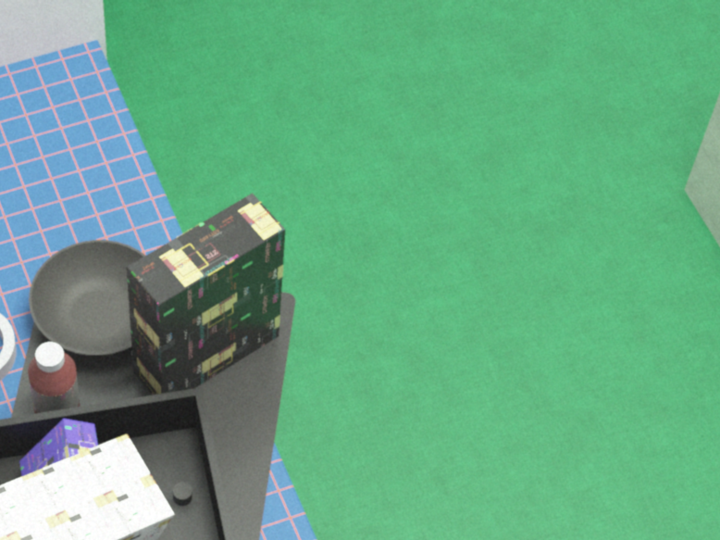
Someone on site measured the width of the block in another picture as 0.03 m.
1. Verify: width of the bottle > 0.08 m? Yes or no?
No
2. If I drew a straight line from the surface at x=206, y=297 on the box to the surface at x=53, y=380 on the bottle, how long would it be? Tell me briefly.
Straight line: 0.19 m.
